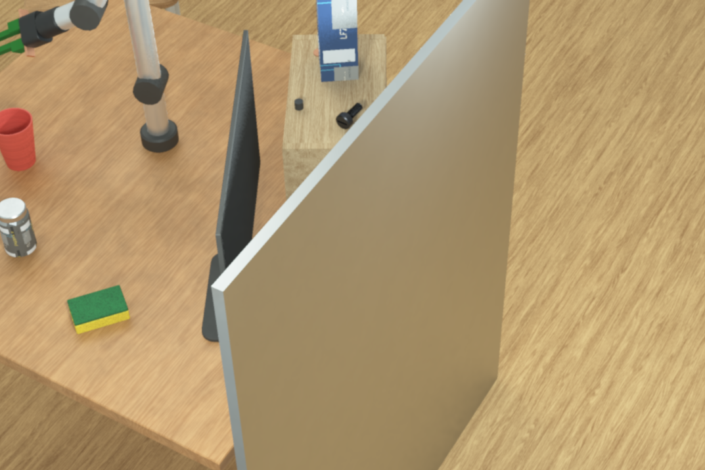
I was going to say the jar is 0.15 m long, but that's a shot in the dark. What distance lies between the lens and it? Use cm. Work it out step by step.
Real size ~ 11.6 cm
Edge pixels: (7, 198), (23, 255)
Size in the image = sqrt((23 - 7)**2 + (255 - 198)**2) = 59 px
Focal length ~ 1350 px
Distance from the camera = focal length * real size / size in the image = 1350 * 11.6 / 59 = 265.4 cm
